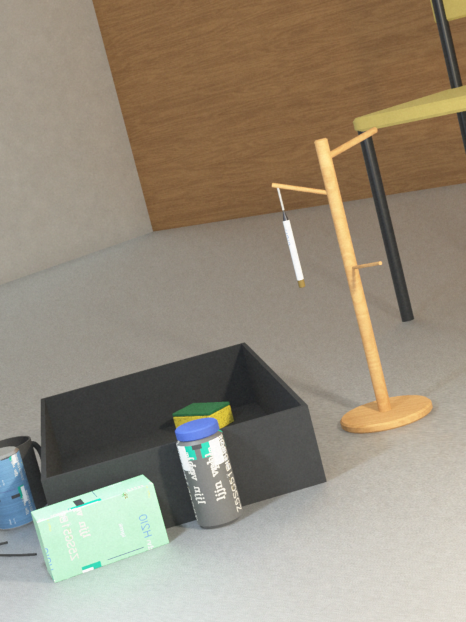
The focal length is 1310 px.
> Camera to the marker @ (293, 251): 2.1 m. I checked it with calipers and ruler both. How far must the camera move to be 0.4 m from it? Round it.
1.7 m
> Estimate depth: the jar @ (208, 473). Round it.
~1.8 m
